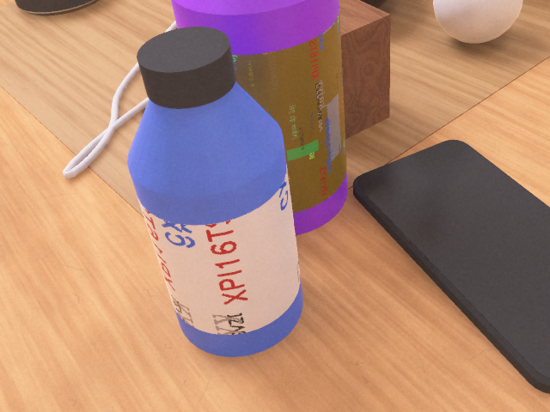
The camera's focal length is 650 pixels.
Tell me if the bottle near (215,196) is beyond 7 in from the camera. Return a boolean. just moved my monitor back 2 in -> true
